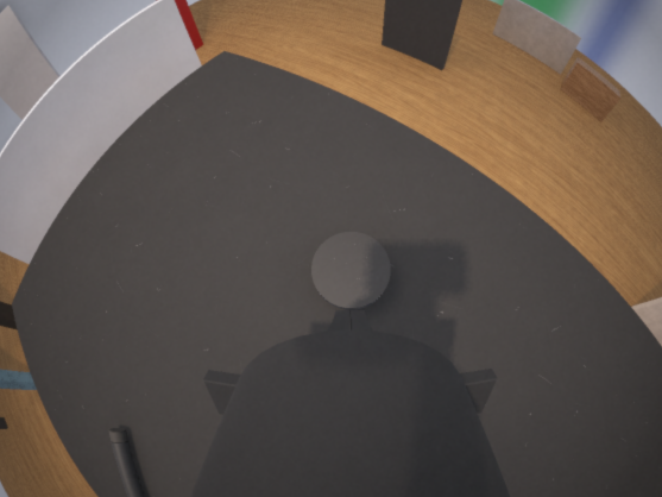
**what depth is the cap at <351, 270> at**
0.187 m

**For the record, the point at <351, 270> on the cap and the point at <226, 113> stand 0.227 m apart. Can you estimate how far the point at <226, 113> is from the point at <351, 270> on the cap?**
0.227 m

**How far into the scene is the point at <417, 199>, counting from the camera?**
0.215 m

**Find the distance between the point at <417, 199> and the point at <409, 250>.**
0.046 m

